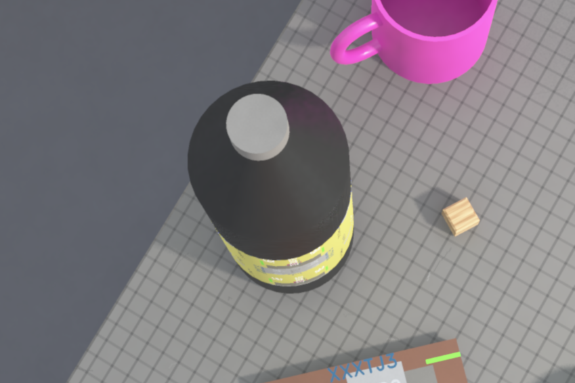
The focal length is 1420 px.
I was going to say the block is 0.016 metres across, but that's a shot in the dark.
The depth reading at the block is 0.968 metres.
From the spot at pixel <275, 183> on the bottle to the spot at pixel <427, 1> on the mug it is 0.34 metres.
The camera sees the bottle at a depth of 0.726 metres.
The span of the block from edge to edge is 0.019 metres.
